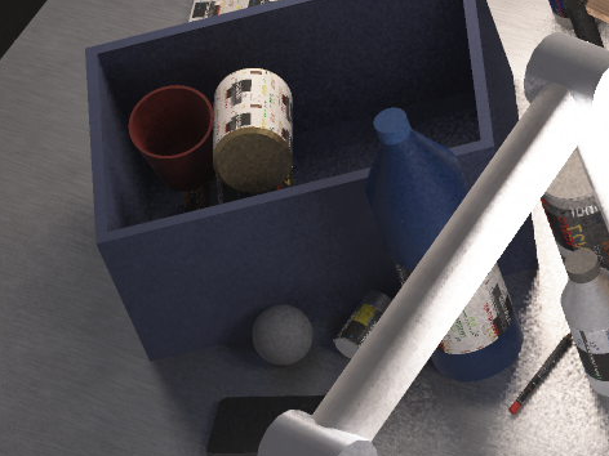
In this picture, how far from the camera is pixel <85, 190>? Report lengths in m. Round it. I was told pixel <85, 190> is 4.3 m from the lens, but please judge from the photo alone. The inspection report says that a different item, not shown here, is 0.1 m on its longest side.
5.2 m
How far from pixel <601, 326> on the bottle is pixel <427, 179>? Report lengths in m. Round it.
0.2 m
